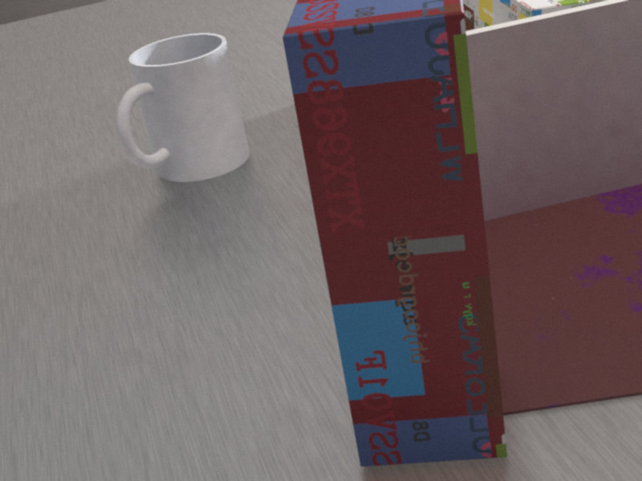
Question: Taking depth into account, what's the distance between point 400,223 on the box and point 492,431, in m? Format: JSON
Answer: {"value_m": 0.108}

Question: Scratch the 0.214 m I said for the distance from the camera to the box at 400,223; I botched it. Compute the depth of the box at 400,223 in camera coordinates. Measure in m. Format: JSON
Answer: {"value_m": 0.399}

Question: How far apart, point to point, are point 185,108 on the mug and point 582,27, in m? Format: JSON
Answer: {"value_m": 0.293}

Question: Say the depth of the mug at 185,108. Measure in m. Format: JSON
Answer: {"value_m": 0.752}

